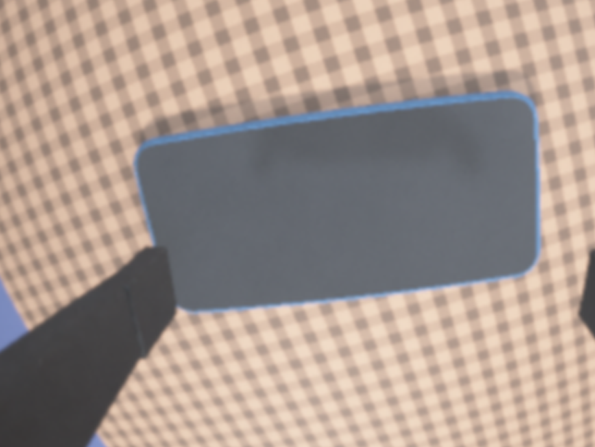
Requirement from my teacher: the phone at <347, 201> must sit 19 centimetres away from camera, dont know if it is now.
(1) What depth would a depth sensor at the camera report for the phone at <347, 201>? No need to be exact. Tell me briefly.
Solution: Close to 18 centimetres.
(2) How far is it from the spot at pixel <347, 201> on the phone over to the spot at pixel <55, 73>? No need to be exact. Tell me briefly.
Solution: Somewhere around 13 centimetres.
